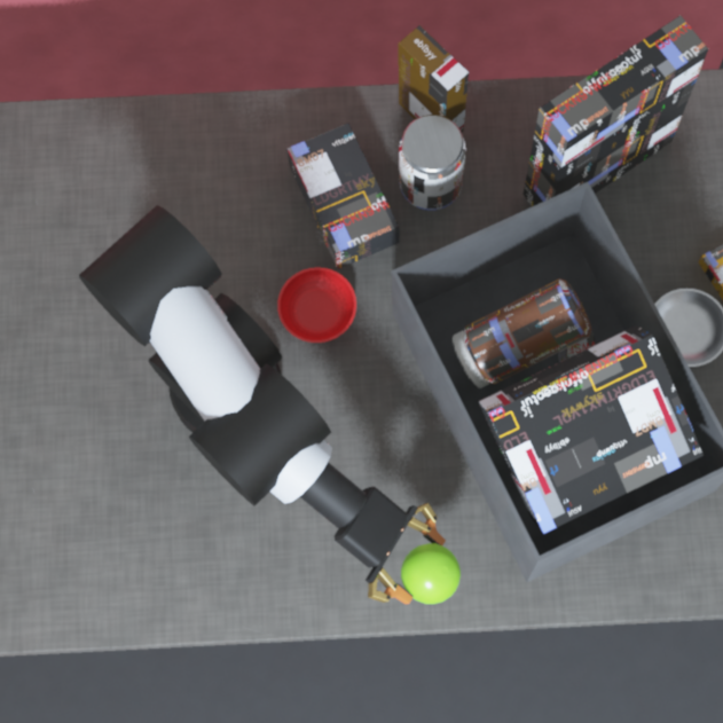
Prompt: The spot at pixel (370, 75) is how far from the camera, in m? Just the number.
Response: 2.65

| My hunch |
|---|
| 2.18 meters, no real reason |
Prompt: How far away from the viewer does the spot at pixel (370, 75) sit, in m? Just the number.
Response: 2.65

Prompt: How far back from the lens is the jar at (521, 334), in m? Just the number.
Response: 1.95

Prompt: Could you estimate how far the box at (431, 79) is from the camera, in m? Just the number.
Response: 2.02

